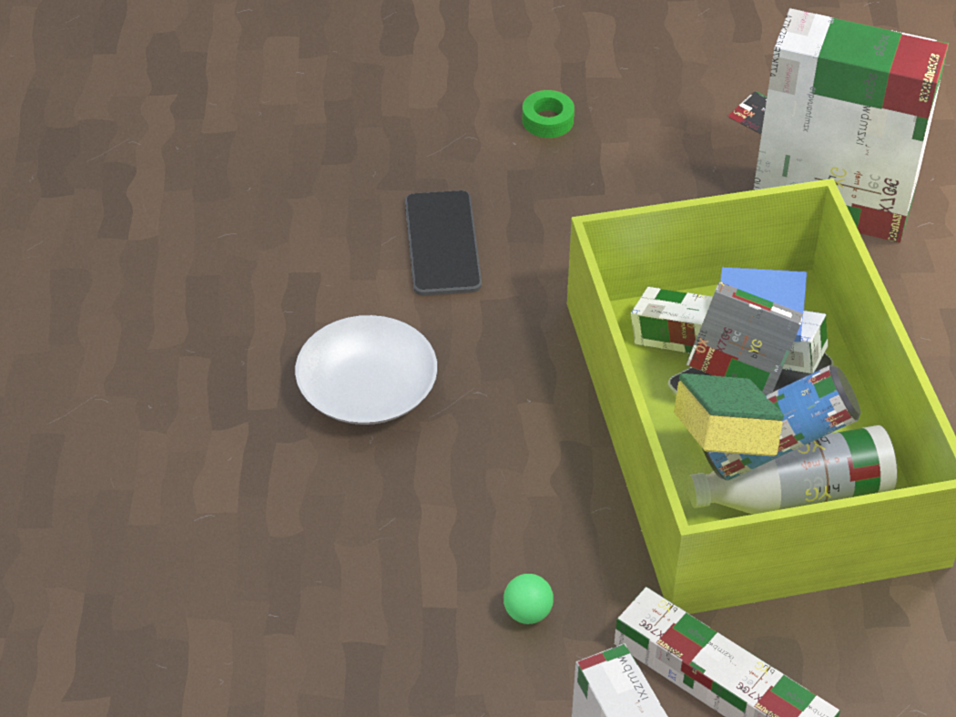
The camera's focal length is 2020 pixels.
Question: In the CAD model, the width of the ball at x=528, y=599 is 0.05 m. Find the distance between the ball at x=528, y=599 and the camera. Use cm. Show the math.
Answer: Physical span ≈ 5.0 cm, as given
Edge pixels: (503, 599), (553, 599)
Apparent span = 553 − 503 = 50 px
Distance = focal length × physical span ÷ apparent span = 2020 × 5.0 ÷ 50 = 202.0 cm
